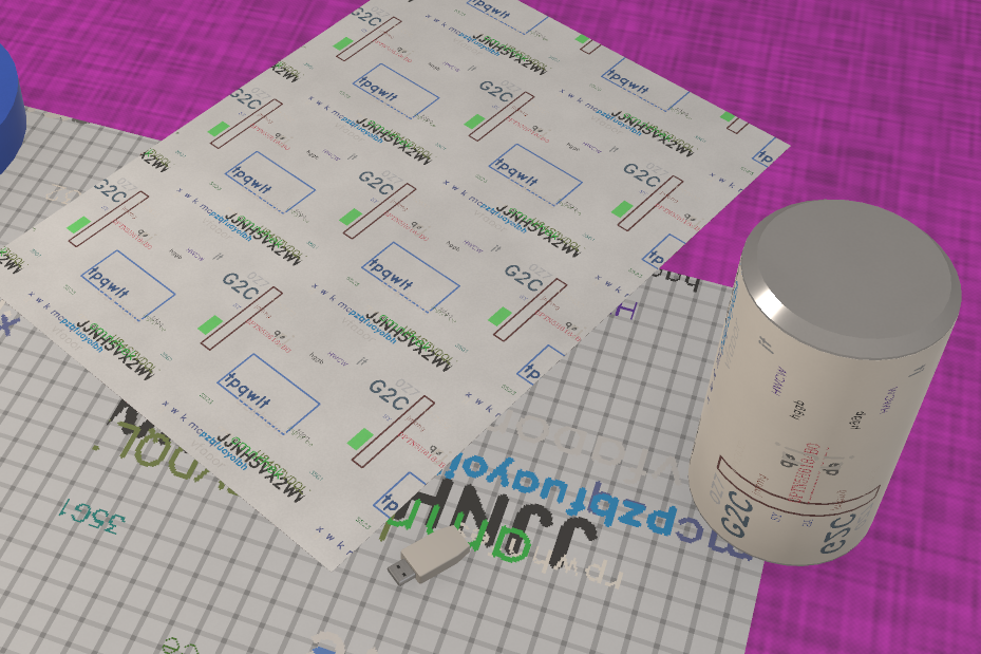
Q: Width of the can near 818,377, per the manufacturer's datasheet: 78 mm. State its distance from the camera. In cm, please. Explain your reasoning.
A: True span ≈ 7.8 cm (your figure)
Opposite edges: (719, 341), (913, 422)
Span in the image = sqrt((913 - 719)^2 + (422 - 341)^2) = 210 px
Focal length ≈ 1540 px
Distance = focal length * true span / span in the image = 1540 * 7.8 / 210 = 57.2 cm
